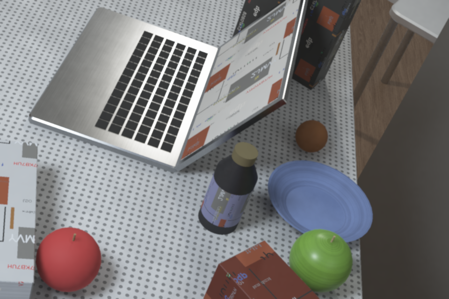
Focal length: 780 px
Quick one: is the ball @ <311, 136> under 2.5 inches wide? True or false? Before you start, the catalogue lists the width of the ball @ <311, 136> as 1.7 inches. true
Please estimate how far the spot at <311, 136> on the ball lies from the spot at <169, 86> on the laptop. In the real scene, the spot at <311, 136> on the ball and the spot at <169, 86> on the laptop are separated by 8.1 inches, point to point.
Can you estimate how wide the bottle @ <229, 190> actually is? The bottle @ <229, 190> measures 1.9 inches across.
